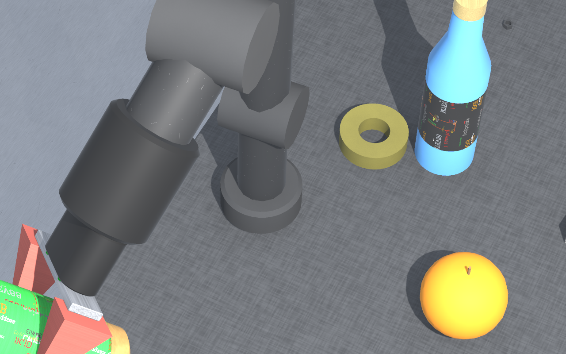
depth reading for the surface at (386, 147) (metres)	1.655
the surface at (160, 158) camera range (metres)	1.038
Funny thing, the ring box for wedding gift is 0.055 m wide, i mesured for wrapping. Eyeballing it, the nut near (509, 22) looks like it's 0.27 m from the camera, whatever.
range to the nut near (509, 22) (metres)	1.78
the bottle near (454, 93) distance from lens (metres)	1.556
